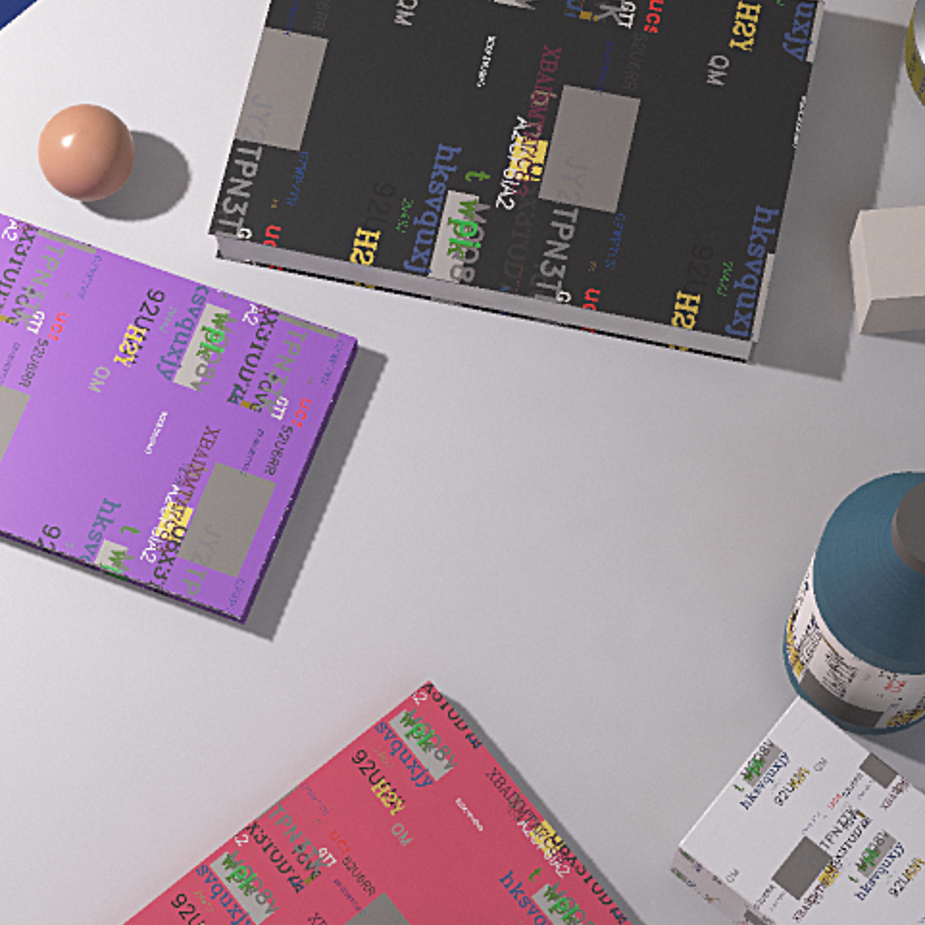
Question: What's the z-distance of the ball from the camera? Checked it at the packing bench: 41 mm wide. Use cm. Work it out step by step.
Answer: True size = 4.1 cm (from the question)
Edge pixels: (37, 152), (133, 152)
Size in pixels = 133 − 37 = 96 px
Focal length ≈ 2480 px
Depth = focal length × true size / size in pixels = 2480 × 4.1 / 96 = 105.9 cm
